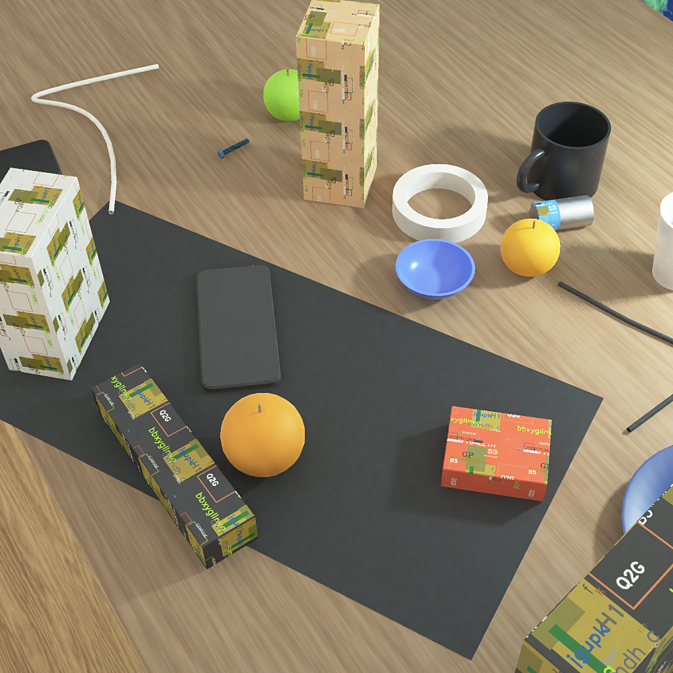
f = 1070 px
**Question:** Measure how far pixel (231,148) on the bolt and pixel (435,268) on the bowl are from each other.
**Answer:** 29.8 cm

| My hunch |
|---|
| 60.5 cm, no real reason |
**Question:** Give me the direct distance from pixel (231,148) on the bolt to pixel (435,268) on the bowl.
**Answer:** 29.8 cm

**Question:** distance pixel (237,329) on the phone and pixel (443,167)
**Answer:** 31.2 cm

